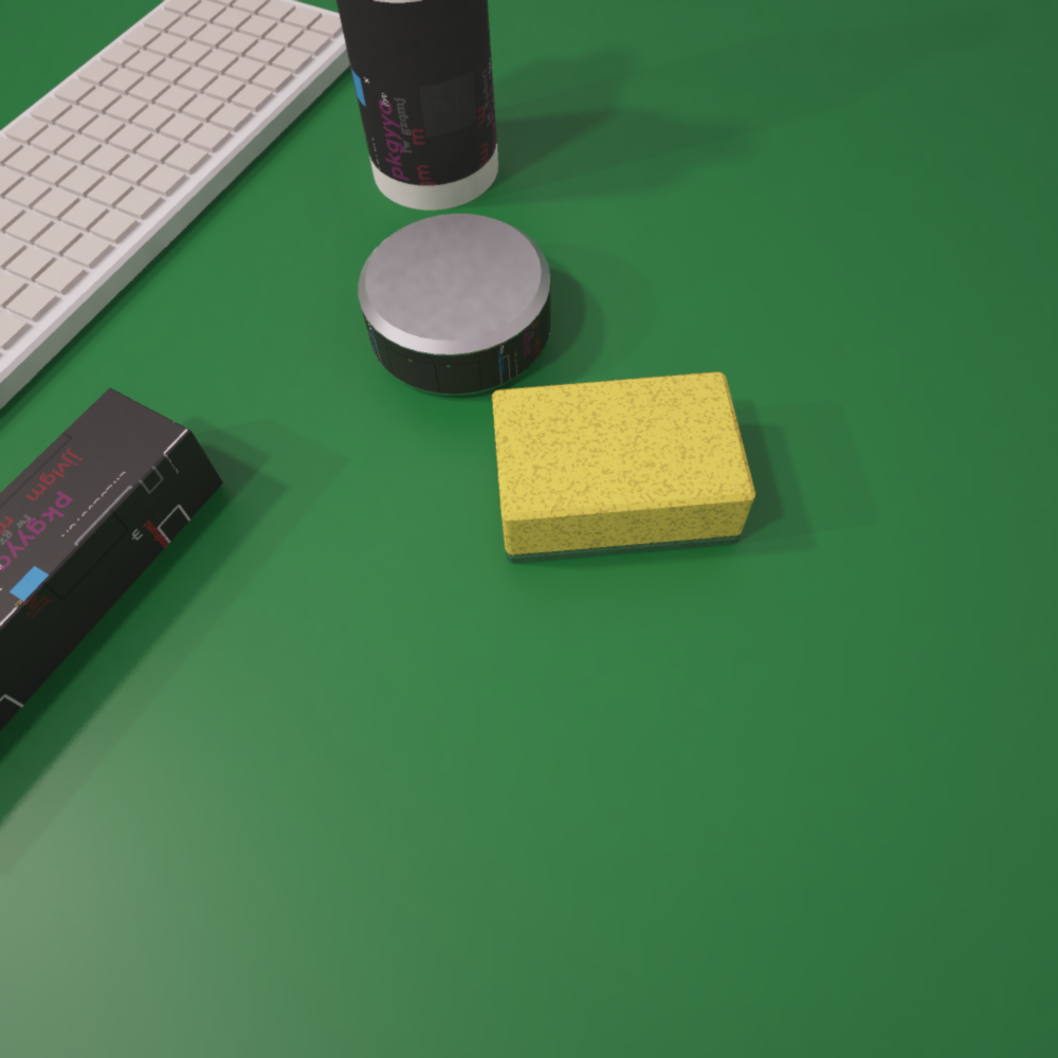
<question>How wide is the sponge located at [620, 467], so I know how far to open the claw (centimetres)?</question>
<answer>around 9.3 centimeters</answer>
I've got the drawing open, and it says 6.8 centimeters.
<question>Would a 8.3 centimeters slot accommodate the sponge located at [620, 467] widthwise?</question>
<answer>yes</answer>
